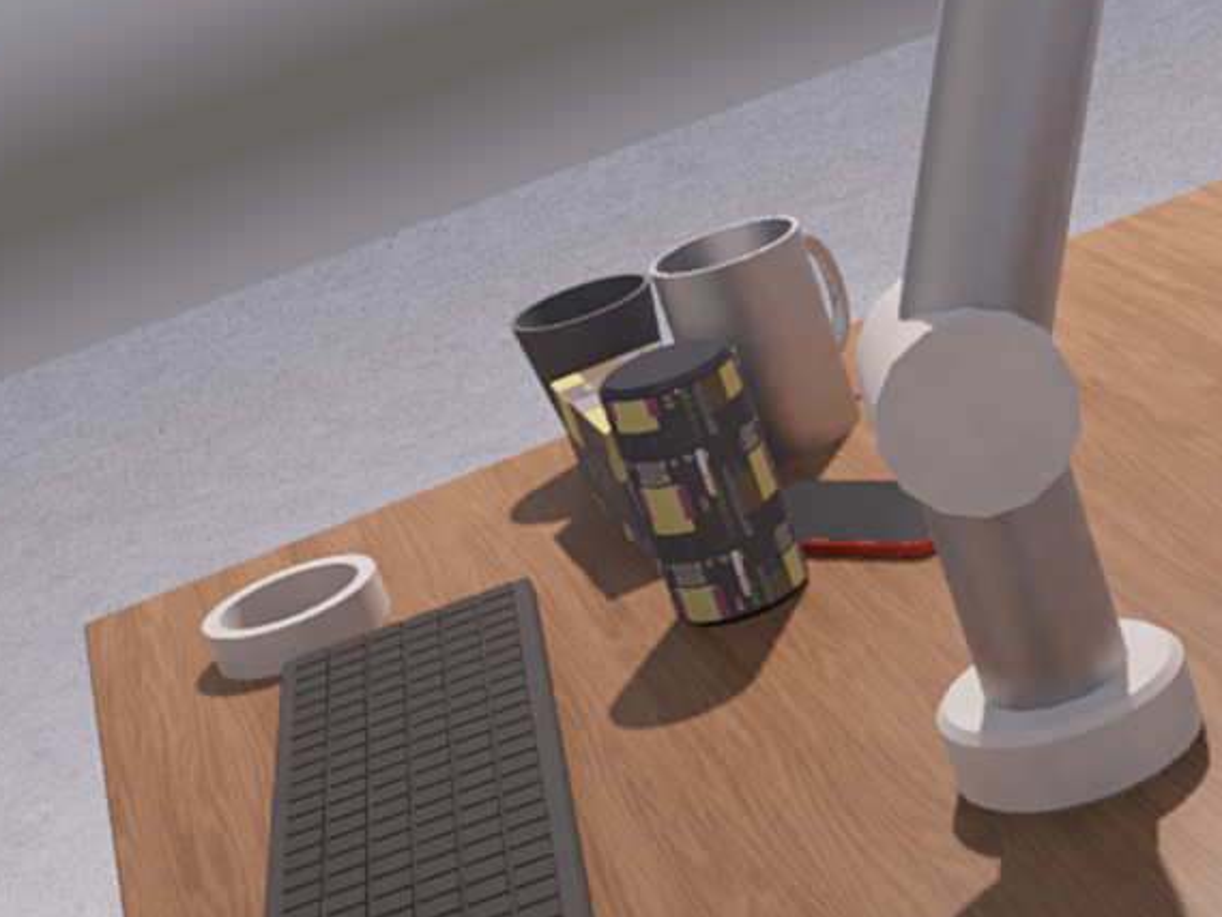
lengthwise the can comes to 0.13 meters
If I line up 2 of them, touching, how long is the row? 0.26 meters
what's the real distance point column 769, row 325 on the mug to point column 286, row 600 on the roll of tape around 0.3 meters
